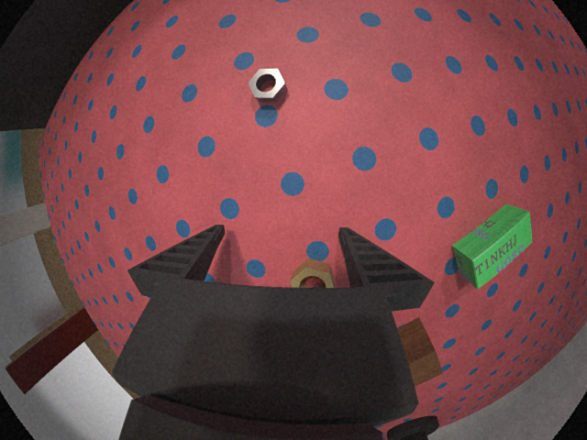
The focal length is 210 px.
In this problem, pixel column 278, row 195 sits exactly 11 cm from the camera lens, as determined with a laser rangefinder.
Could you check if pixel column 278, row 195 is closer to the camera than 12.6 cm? yes
